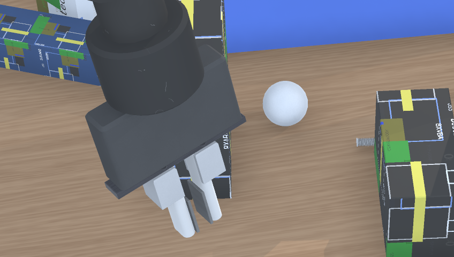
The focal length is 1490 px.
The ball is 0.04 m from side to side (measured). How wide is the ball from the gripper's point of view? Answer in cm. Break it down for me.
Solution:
Real size = 4.0 cm (given)
So the width is 4.0 cm.
